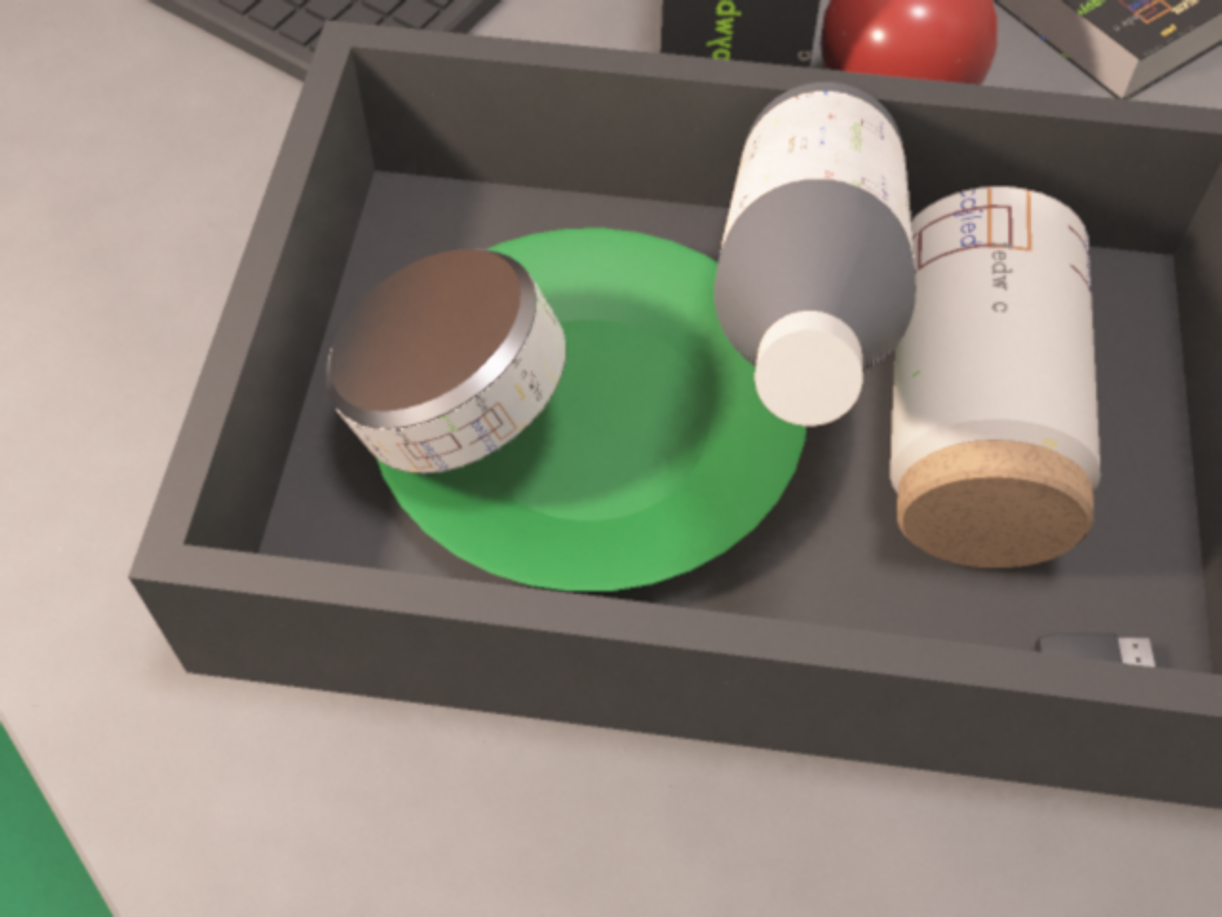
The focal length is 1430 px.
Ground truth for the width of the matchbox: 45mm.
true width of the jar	70mm
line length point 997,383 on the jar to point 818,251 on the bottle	102mm
